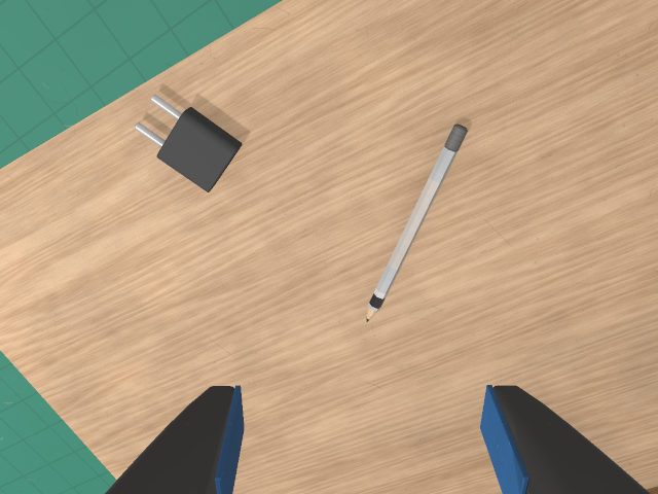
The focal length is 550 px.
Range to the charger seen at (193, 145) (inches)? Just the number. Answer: 11.7
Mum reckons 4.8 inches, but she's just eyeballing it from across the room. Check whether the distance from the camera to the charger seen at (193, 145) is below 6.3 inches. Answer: nope
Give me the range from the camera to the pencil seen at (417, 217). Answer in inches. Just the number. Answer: 12.4
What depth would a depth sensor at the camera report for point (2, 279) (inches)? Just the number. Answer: 14.4
